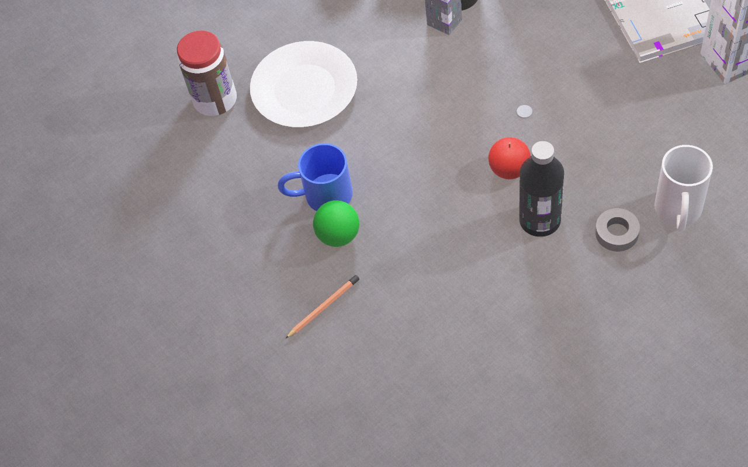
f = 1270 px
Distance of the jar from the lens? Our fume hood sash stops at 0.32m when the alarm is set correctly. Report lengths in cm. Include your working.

True size ≈ 14.2 cm
Endpoints: (192, 31), (220, 113)
Size in pixels = √((220 − 192)² + (113 − 31)²) = 87 px
Distance from the camera = focal length × true size ÷ size in pixels = 1270 × 14.2 ÷ 87 = 207.3 cm
